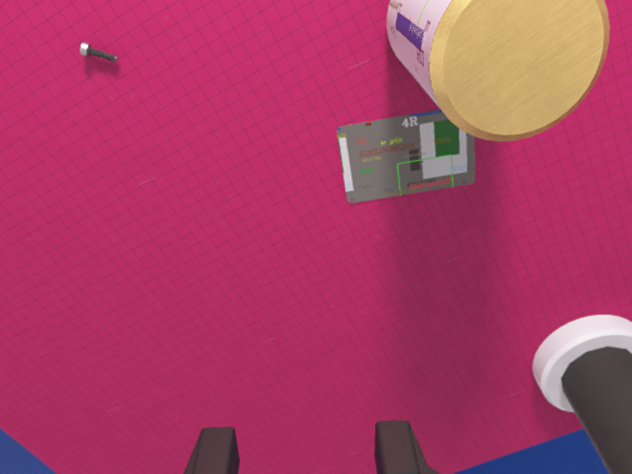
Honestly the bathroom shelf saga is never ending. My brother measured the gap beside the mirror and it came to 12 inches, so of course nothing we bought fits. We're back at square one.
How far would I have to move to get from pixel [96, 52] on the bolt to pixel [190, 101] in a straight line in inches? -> 2
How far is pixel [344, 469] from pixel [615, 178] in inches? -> 14
